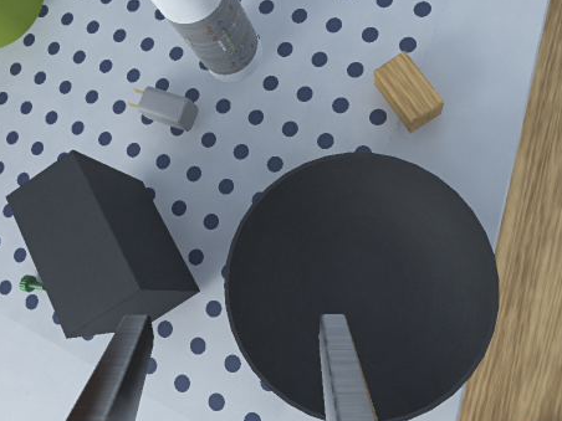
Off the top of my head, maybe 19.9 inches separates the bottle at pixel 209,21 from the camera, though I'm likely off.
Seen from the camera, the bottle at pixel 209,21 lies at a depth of 12.8 inches.
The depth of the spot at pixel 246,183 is 15.5 inches.
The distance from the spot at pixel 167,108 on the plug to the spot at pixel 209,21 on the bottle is 3.6 inches.
